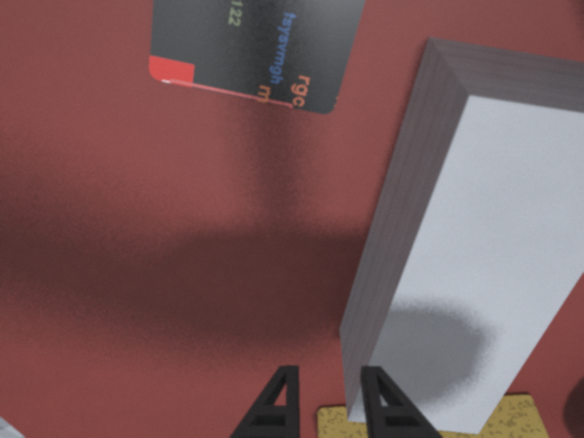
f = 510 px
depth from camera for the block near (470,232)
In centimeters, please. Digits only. 13
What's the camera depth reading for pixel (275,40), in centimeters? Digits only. 14
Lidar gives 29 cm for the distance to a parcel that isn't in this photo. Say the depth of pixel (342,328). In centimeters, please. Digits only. 20
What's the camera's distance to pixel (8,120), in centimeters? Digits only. 16
